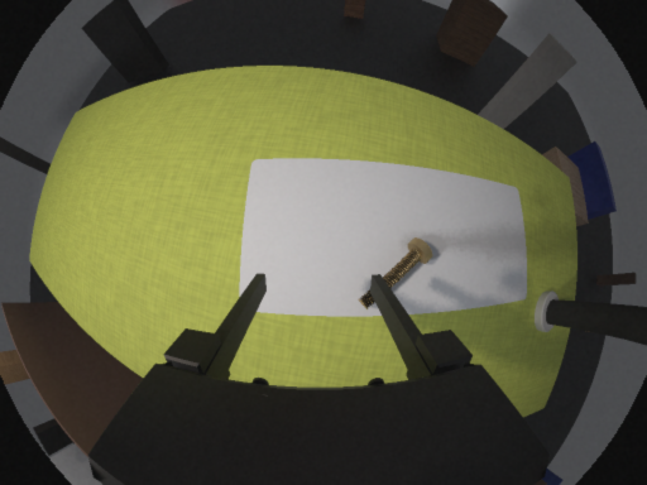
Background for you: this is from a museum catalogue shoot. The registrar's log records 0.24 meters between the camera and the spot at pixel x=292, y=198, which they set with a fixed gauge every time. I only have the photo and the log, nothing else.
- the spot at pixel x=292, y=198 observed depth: 0.24 meters
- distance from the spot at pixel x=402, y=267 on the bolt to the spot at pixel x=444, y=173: 0.15 meters
